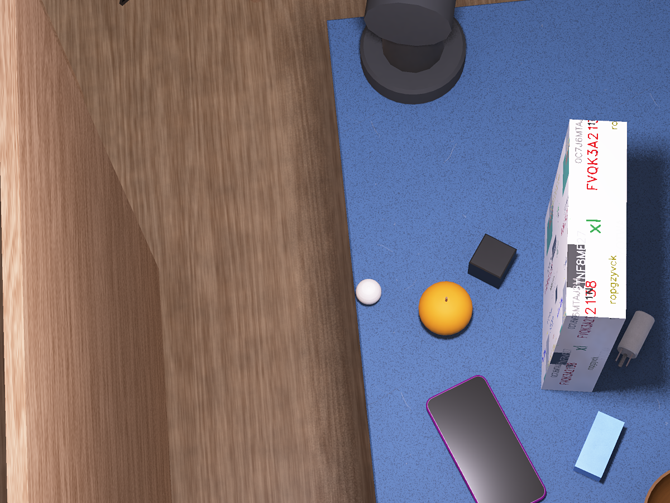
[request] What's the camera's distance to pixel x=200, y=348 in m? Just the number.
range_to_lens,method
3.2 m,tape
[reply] 3.2
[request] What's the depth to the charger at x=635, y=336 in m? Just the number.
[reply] 2.07
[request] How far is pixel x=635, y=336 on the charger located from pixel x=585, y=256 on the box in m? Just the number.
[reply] 0.32
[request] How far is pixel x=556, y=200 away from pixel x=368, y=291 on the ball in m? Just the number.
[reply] 0.29
